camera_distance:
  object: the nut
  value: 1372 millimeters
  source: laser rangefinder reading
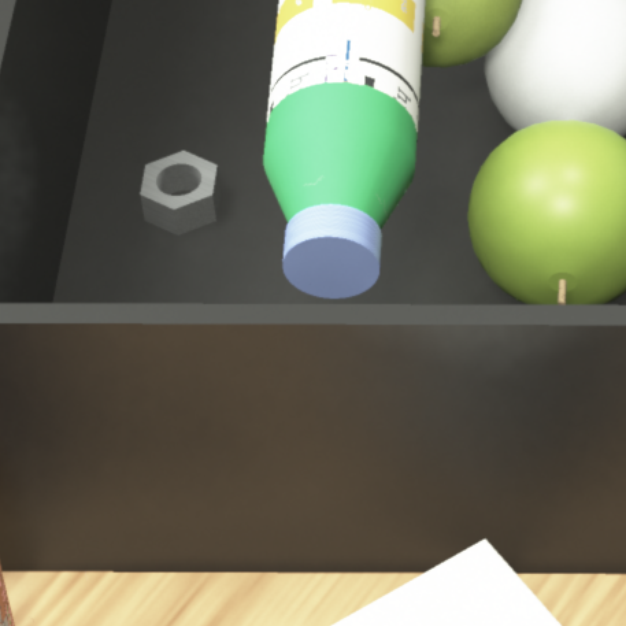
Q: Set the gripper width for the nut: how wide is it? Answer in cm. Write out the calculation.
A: Depth: about 137.2 cm, as given
Endpoints: (141, 193), (219, 193)
Size in the image = 219 - 141 = 78 px
Focal length: about 3240 px
Physical size = depth * size in the image / focal length = 137.2 * 78 / 3240 = 3.3 cm
